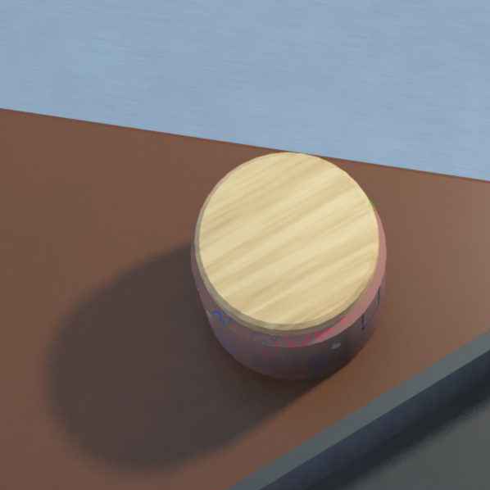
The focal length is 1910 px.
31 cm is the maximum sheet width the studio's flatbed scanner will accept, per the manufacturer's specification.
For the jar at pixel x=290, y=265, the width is 8 cm.
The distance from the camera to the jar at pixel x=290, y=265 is 76 cm.
